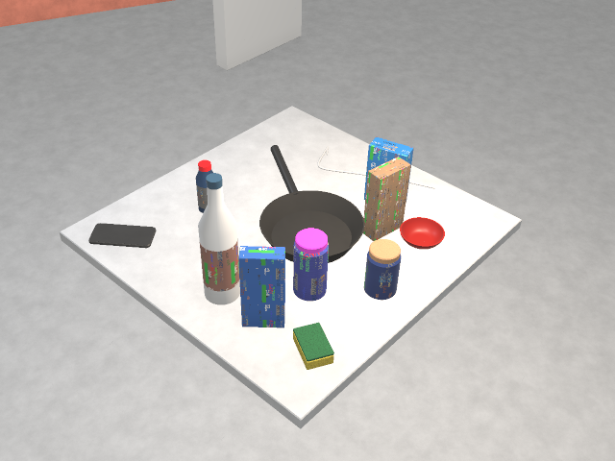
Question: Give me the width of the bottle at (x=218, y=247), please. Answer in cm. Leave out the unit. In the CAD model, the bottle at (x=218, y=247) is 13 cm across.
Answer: 13

